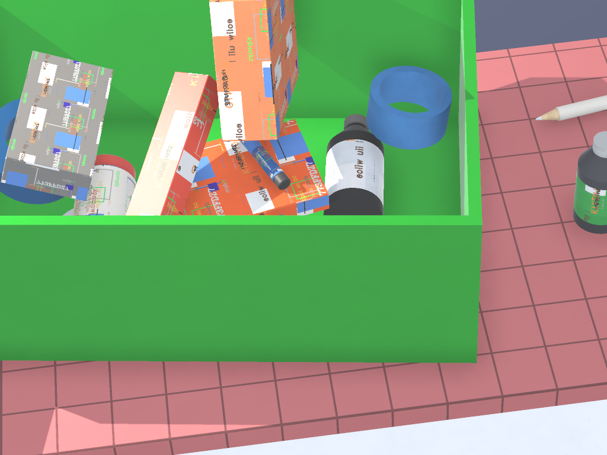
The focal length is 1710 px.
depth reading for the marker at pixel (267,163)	1.9m
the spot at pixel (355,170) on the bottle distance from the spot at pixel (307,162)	0.1m
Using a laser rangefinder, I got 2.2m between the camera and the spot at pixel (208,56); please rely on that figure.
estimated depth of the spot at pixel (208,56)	2.2m
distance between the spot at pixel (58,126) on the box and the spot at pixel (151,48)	0.3m
